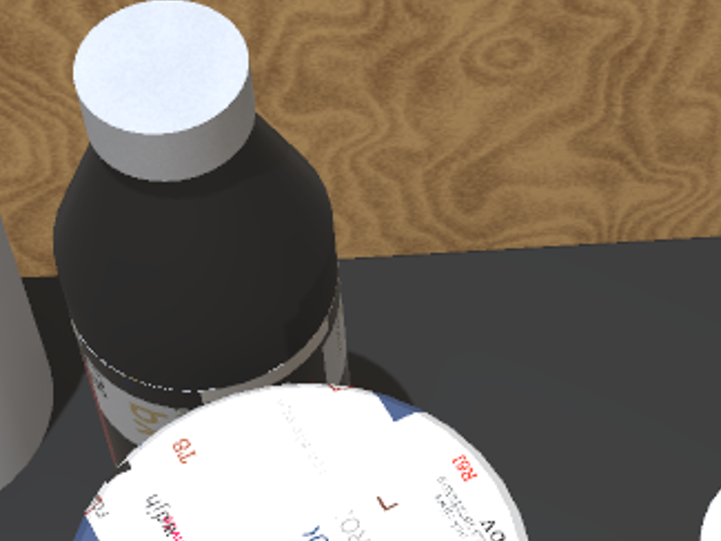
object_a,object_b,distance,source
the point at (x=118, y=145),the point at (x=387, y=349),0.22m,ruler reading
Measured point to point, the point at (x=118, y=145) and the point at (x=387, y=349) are 0.22m apart.
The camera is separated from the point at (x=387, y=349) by 0.682m.
